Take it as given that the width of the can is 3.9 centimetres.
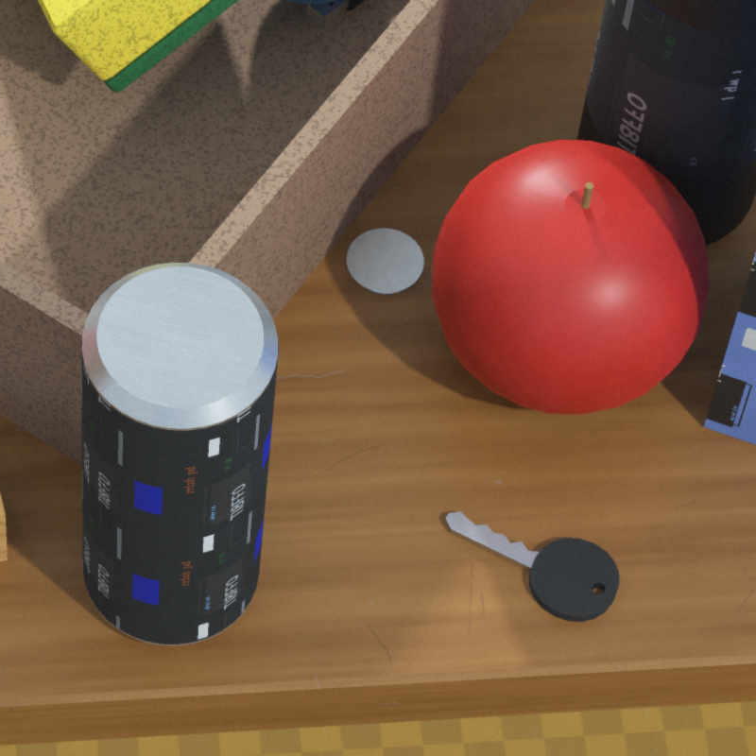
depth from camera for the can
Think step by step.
True size ≈ 3.9 cm (your figure)
Endpoints: (82, 454), (268, 454)
Size in pixels = 268 - 82 = 186 px
Focal length ≈ 3400 px
Depth = focal length * true size / size in pixels = 3400 * 3.9 / 186 = 71.3 cm
